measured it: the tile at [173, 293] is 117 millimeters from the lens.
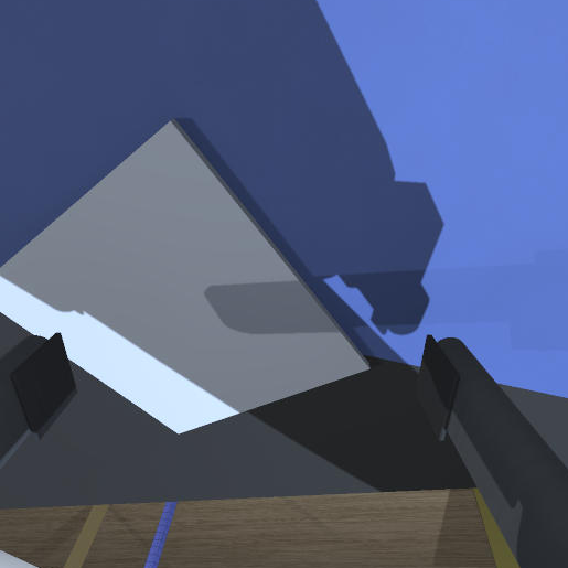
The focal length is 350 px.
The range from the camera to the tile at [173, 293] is 117 millimeters.
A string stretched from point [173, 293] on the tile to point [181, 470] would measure 136 millimeters.
